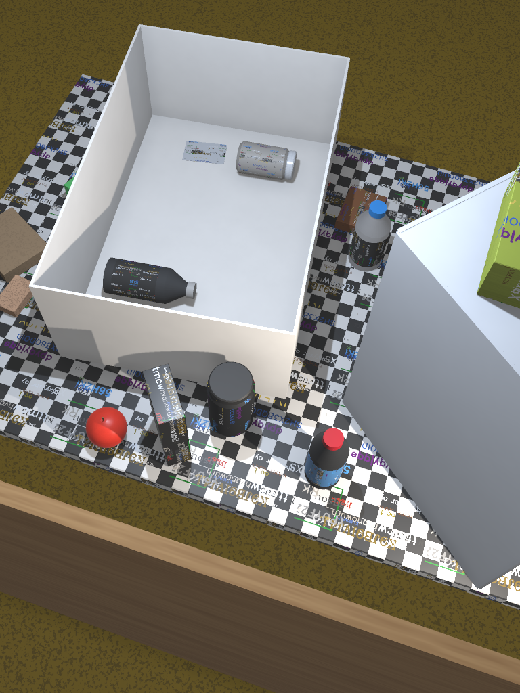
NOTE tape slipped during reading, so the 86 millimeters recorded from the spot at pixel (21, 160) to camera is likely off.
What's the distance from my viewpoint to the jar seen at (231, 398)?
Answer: Relative to the camera, the jar seen at (231, 398) sits at a depth of 1074 millimeters.
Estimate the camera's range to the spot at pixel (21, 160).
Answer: The depth of the spot at pixel (21, 160) is 2323 millimeters.
